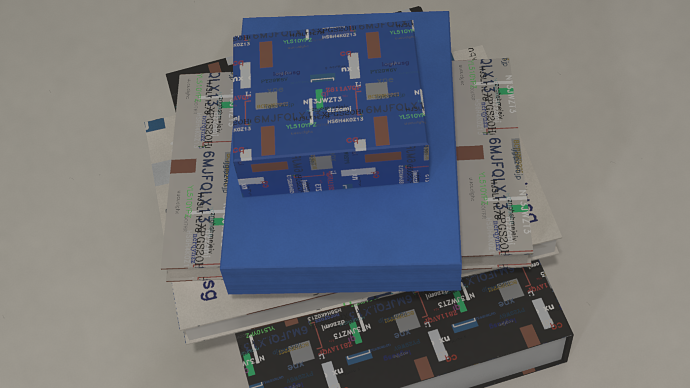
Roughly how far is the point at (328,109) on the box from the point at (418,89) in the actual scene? In the real scene, the point at (328,109) on the box and the point at (418,89) are separated by 4.2 centimetres, point to point.
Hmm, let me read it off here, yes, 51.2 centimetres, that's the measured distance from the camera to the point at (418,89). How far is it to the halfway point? It works out to 25.6 centimetres.
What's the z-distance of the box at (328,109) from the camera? The box at (328,109) is at a depth of 50.9 centimetres.
